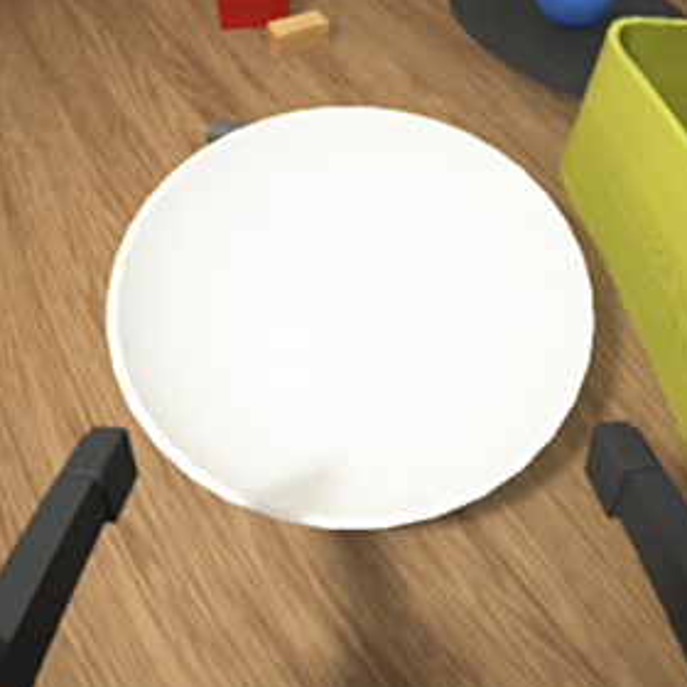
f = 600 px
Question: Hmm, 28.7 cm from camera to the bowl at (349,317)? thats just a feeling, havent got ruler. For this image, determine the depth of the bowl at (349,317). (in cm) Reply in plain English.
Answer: The distance between the lens and the bowl at (349,317) is 24.9 centimeters.

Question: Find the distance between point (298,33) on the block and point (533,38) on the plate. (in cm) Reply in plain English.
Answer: A string stretched from point (298,33) on the block to point (533,38) on the plate would measure 15.5 centimeters.

